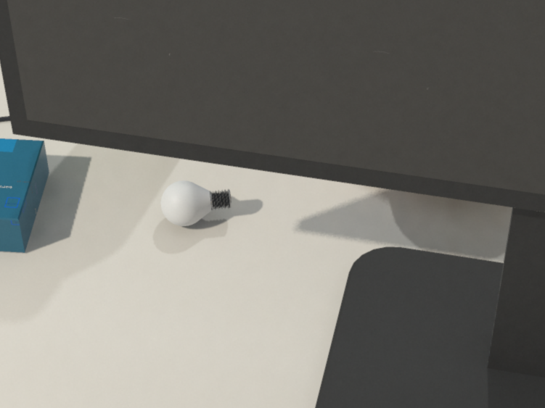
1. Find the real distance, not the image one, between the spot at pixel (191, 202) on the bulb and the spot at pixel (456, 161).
about 22 centimeters
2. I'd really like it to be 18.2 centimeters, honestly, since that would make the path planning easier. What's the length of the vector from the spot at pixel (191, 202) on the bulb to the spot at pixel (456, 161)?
about 22 centimeters
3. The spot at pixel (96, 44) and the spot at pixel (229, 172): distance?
about 24.1 centimeters
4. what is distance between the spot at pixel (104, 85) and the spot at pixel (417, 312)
about 22.5 centimeters
